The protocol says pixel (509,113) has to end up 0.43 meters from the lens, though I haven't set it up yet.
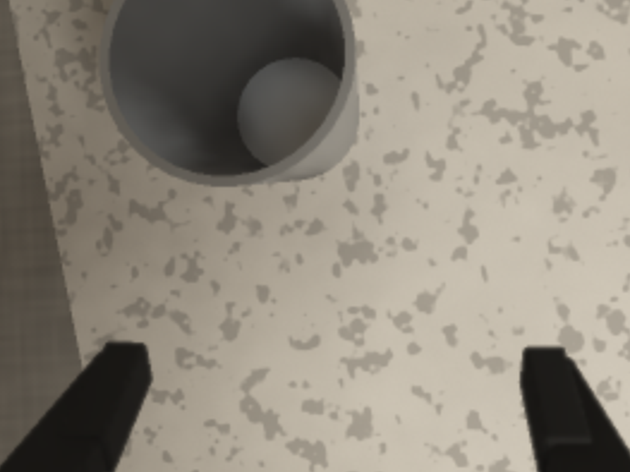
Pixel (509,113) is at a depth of 0.297 meters.
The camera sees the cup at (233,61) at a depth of 0.293 meters.
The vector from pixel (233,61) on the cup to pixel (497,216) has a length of 0.116 meters.
